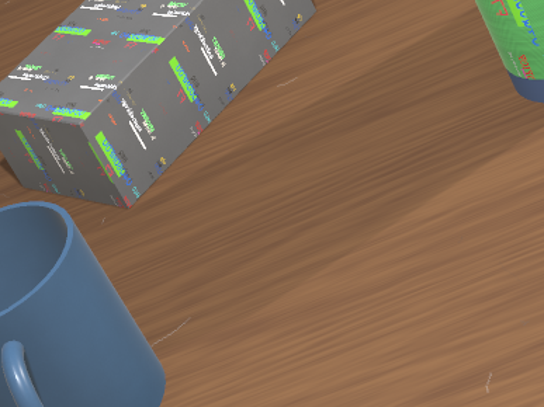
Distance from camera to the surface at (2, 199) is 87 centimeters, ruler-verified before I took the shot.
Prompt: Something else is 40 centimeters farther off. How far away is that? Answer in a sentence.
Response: That would be 127 centimeters.

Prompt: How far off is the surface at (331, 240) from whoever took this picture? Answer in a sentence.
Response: The camera is 75.1 centimeters from the surface at (331, 240).

